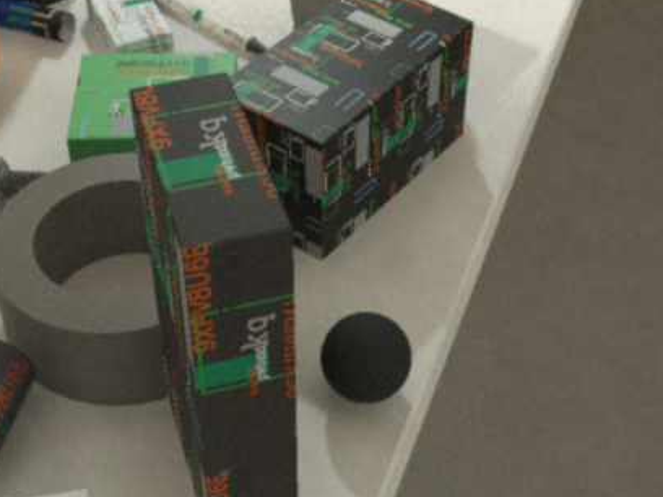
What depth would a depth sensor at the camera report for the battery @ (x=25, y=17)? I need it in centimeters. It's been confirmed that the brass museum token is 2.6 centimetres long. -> Roughly 74.4 cm
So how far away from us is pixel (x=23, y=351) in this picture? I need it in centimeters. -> Roughly 55.4 cm
